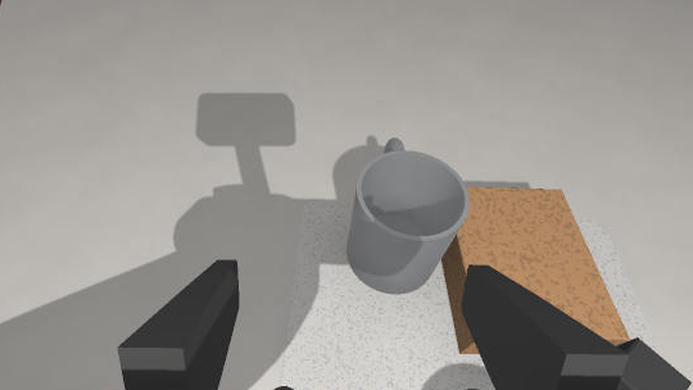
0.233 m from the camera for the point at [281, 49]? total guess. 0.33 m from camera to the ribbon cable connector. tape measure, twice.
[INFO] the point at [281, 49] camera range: 0.472 m
